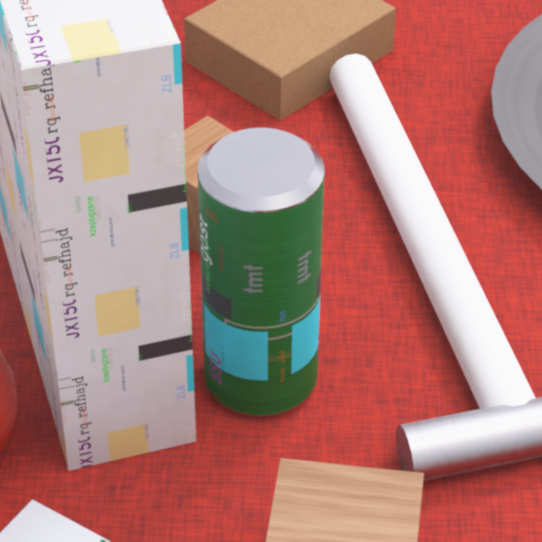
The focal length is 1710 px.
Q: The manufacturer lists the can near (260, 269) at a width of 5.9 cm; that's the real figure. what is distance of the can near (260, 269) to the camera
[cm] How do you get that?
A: Physical span ≈ 5.9 cm (given)
Opposite edges: (201, 272), (320, 272)
Span in the image = 320 - 201 = 119 px
Depth = focal length × physical span / span in the image = 1710 × 5.9 / 119 = 84.8 cm
